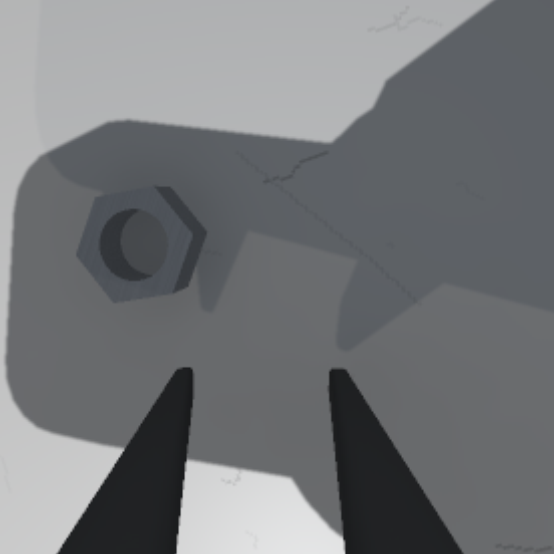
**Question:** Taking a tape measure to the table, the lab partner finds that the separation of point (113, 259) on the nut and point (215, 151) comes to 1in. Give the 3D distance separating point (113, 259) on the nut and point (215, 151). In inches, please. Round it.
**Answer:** 1in

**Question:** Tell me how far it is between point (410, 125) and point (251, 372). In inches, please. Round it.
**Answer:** 2in

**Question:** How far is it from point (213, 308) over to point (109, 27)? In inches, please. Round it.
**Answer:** 2in

